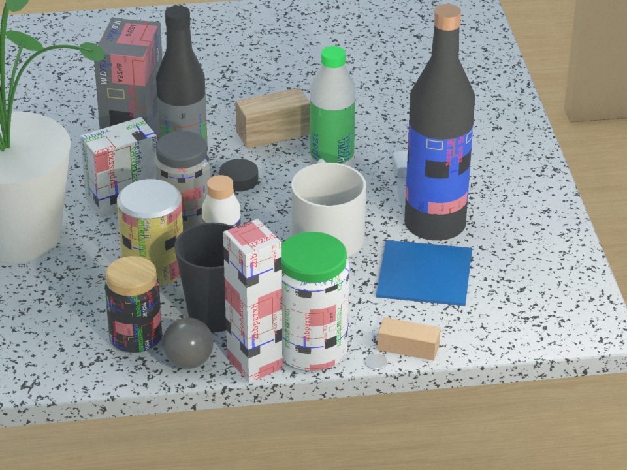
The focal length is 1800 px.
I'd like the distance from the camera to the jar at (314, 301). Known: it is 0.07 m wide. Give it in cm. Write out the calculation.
Actual size ≈ 7.0 cm, as given
Edges: (282, 301), (348, 301)
Size in pixels = 348 - 282 = 66 px
Depth = focal length × actual size / size in pixels = 1800 × 7.0 / 66 = 190.9 cm
